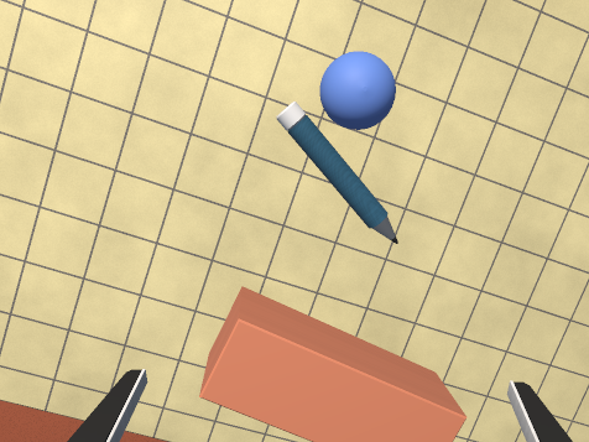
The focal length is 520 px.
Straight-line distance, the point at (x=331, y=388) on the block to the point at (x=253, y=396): 43 mm.
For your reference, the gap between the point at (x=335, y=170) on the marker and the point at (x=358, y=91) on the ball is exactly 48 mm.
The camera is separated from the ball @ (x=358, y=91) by 251 mm.
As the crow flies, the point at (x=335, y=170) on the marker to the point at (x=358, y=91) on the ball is 48 mm.
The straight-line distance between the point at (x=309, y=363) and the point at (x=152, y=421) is 121 mm.
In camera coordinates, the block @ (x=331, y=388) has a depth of 264 mm.
